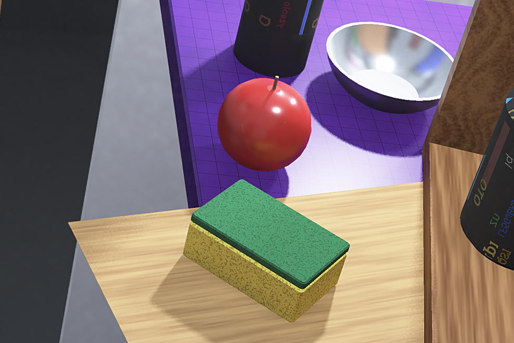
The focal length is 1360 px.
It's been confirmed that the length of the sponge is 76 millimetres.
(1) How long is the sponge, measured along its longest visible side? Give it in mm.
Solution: 76 millimetres.
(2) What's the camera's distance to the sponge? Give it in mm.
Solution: 653 millimetres.
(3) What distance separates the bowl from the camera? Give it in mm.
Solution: 855 millimetres.
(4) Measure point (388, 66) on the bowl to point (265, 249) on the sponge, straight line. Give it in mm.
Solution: 244 millimetres.
